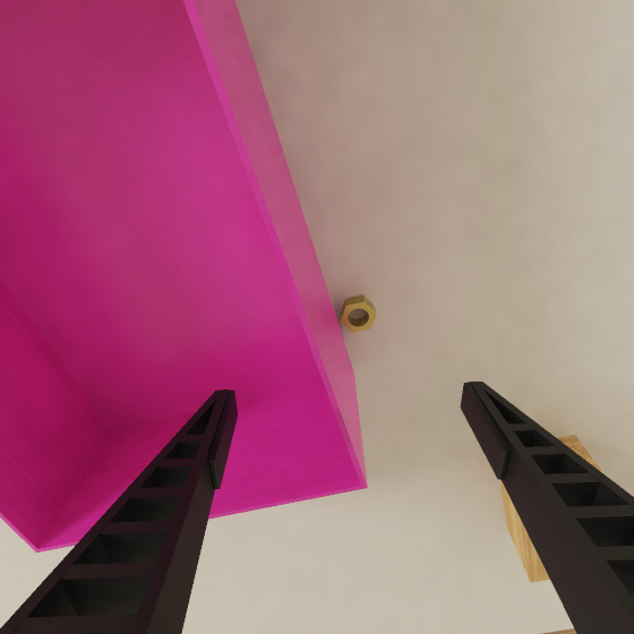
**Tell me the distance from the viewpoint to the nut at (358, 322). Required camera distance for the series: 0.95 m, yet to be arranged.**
around 0.215 m

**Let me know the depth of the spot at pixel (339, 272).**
around 0.206 m

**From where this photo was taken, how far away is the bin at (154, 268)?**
around 0.203 m

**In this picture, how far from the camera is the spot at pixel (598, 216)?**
around 0.191 m

